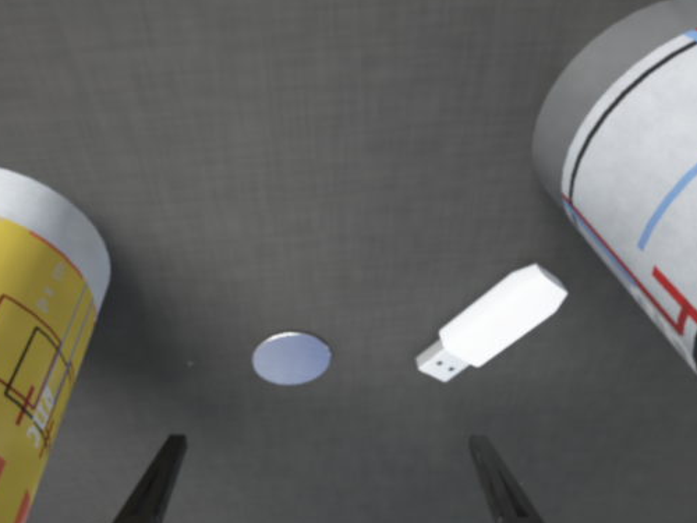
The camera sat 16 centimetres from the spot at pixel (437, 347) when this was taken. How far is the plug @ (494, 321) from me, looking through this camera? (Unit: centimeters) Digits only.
14.9
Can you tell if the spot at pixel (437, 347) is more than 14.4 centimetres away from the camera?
Yes
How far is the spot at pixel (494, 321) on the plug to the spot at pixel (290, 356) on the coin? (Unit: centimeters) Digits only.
6.1
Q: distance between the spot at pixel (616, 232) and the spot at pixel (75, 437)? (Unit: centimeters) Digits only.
17.7
